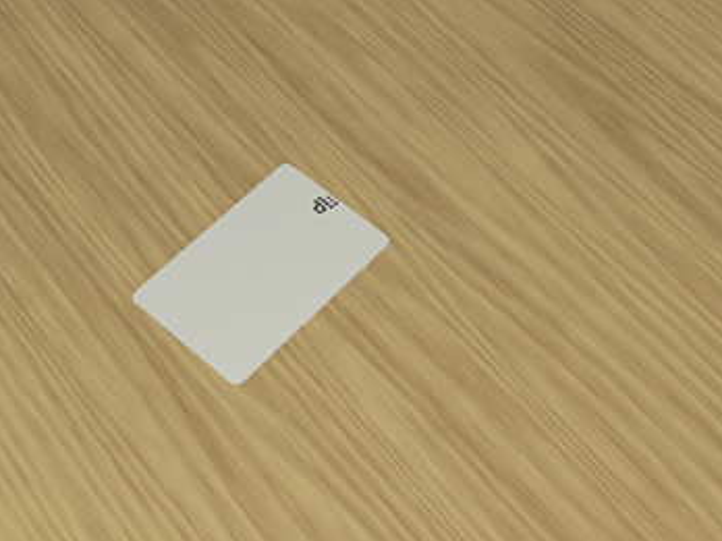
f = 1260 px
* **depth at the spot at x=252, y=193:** 0.486 m
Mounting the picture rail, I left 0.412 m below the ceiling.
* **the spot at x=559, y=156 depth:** 0.51 m
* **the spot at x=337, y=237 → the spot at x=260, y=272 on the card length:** 0.033 m
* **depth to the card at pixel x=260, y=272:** 0.467 m
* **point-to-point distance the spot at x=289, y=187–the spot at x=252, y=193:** 0.015 m
